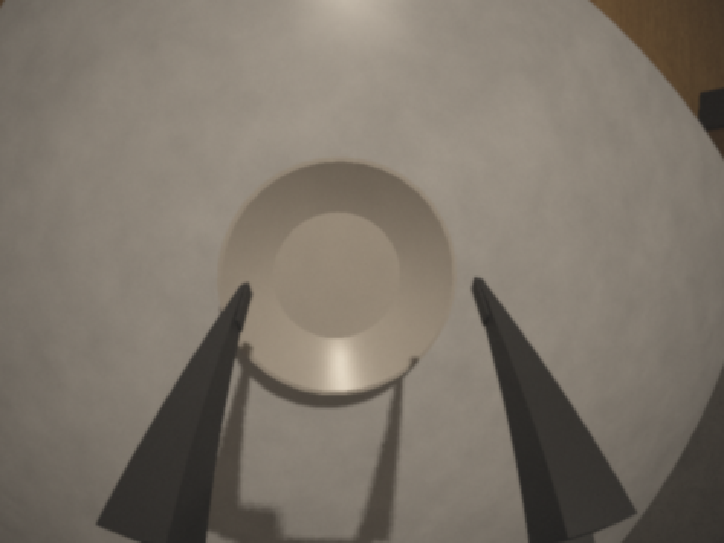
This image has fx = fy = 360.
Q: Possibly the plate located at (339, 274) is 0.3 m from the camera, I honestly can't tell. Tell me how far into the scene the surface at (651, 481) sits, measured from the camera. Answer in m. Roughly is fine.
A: The depth is 0.39 m.
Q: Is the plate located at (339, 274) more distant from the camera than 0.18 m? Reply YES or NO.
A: YES.
